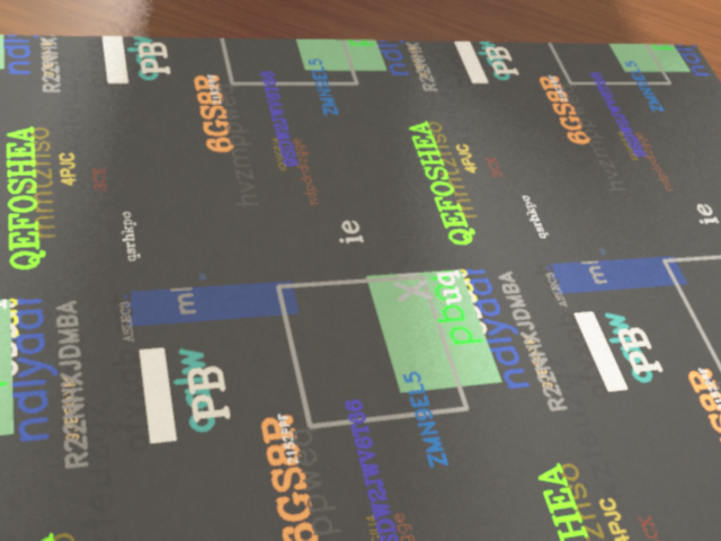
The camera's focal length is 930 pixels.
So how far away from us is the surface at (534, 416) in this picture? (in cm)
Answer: Maybe 18 centimeters.
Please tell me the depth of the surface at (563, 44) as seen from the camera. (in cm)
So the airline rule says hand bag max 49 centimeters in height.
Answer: Around 26 centimeters.
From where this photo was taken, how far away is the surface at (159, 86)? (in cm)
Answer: Somewhere near 22 centimeters.
